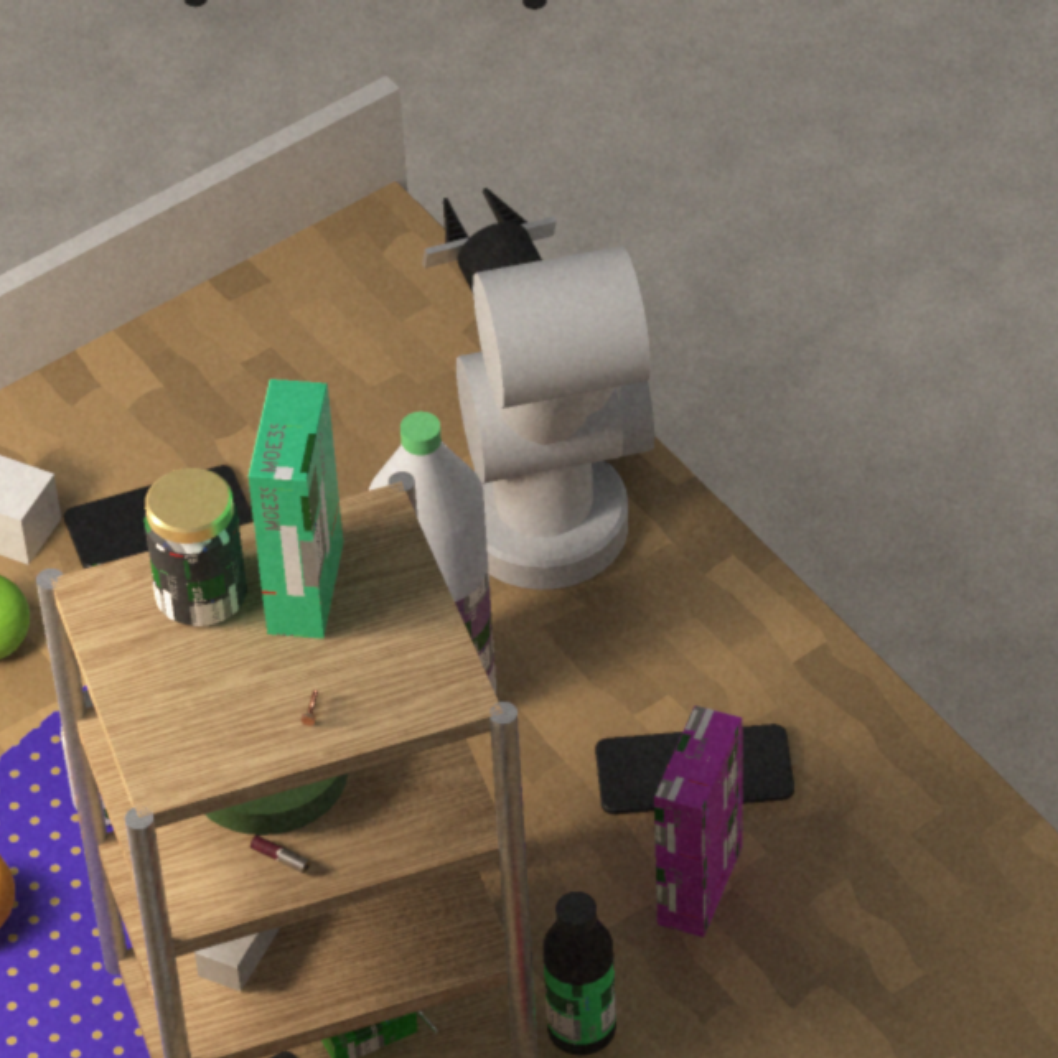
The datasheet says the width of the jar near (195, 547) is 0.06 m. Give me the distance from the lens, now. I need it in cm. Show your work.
Physical size = 6.0 cm (as stated)
Edges: (148, 552), (240, 541)
Size in the image = √((240 - 148)² + (552 - 541)²) = 93 px
Focal length ≈ 4840 px
Distance from the camera = focal length × physical size / size in the image = 4840 × 6.0 / 93 = 312.3 cm
